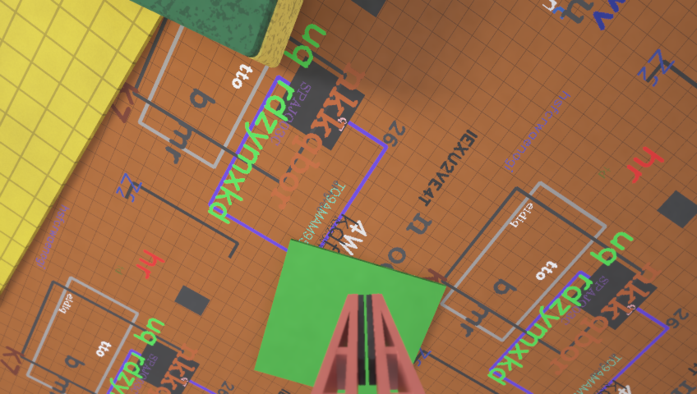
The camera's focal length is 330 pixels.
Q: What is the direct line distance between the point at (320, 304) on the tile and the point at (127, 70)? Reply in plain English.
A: About 6.2 inches apart.
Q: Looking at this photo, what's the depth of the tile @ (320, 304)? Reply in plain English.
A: I'd say 7.5 inches.
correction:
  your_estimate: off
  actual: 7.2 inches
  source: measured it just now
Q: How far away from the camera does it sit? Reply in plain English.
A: That's 7.2 inches.
